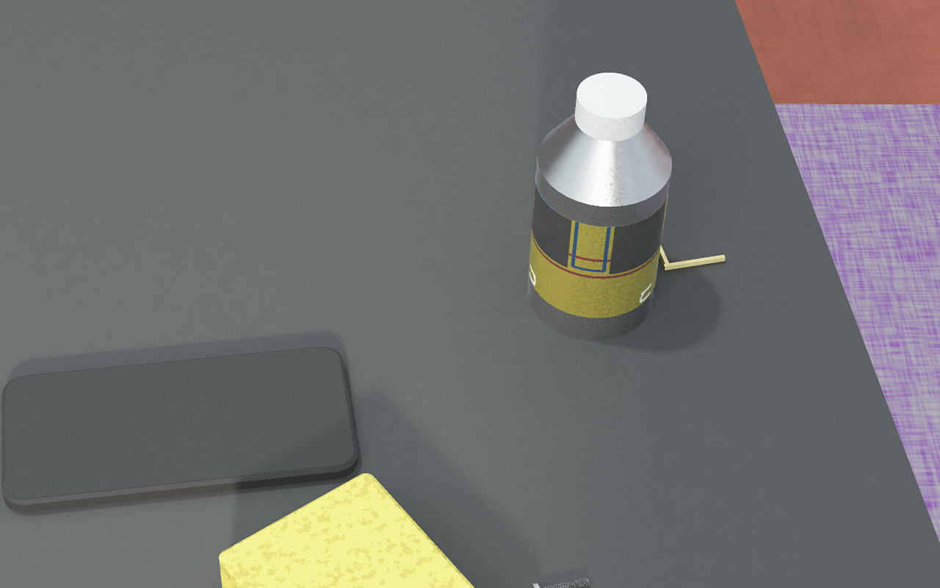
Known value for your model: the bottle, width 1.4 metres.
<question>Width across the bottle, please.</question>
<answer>I think there's been a mix-up: it looks like 0.058 metres, not 1.4 metres.</answer>
